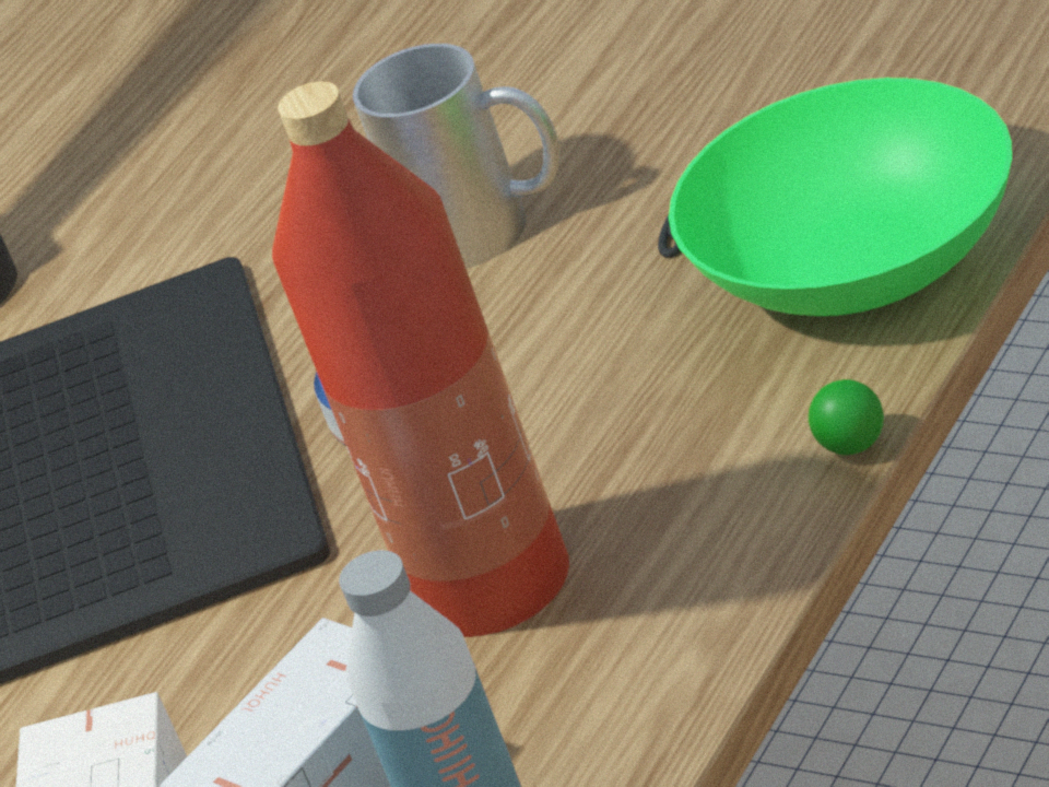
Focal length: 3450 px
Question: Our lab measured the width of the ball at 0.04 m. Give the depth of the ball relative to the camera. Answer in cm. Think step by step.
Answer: Actual size ≈ 4.0 cm (as stated)
Opposite edges: (809, 417), (883, 417)
Apparent size = 883 - 809 = 74 px
Depth = focal length · actual size / apparent size = 3450 · 4.0 / 74 = 186.5 cm
